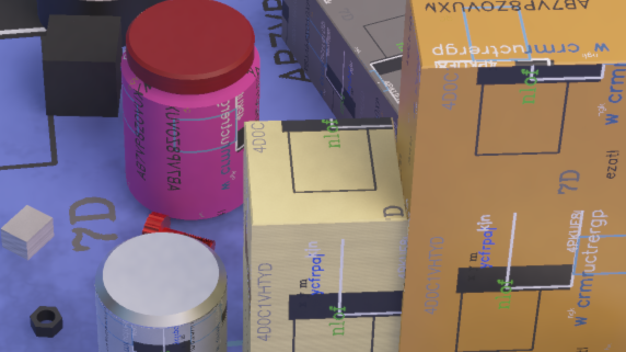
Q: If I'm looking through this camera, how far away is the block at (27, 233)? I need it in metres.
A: roughly 1.25m
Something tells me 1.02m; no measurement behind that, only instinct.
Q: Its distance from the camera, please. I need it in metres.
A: roughly 1.25m
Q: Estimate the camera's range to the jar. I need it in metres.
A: roughly 1.21m
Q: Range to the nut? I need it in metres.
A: roughly 1.21m
